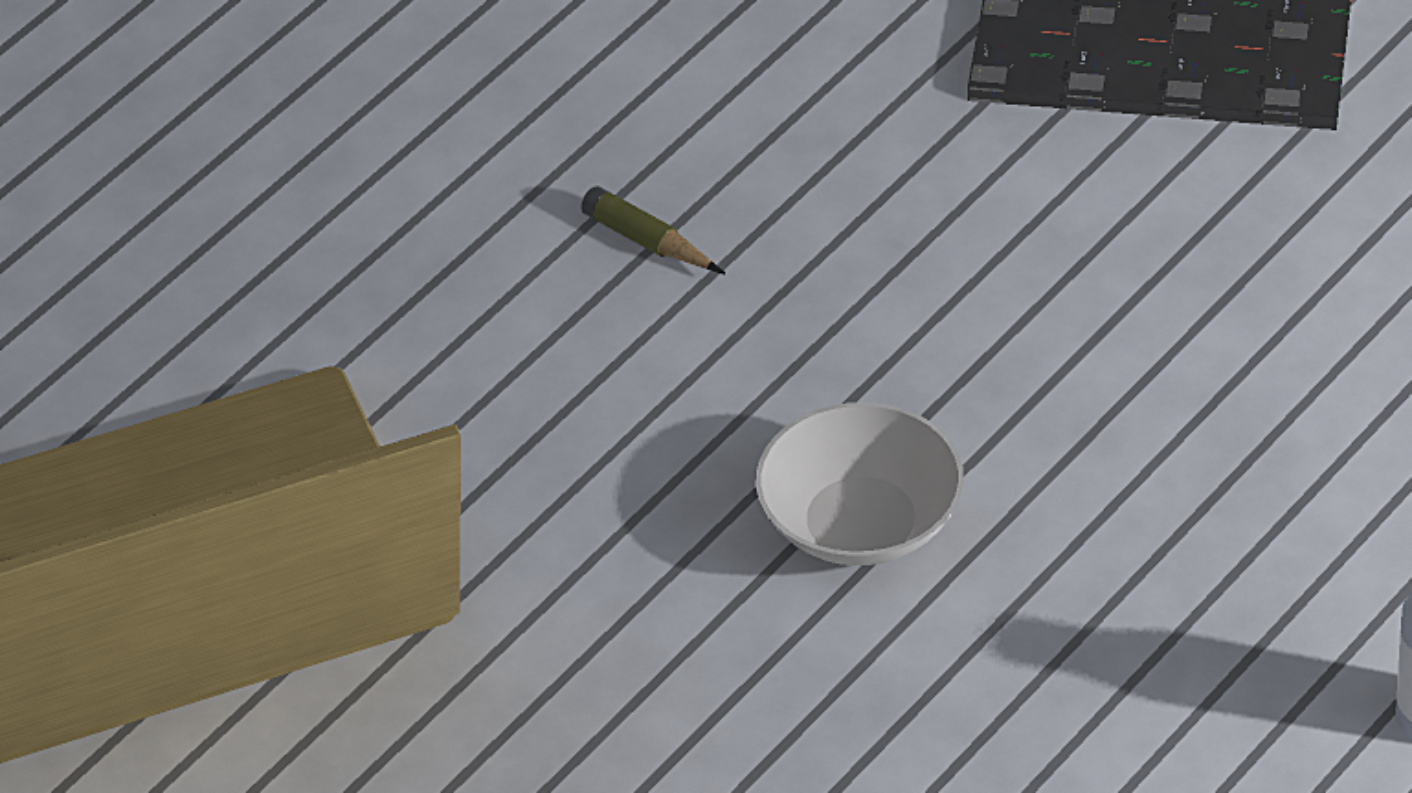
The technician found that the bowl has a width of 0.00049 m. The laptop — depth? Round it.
Around 3.3 m.
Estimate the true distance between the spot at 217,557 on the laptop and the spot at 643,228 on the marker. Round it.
Around 0.4 m.
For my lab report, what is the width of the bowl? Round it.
It looks closer to 0.1 m, so I'd double-check that 0.00049 m.
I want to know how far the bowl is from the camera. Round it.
Around 3.6 m.
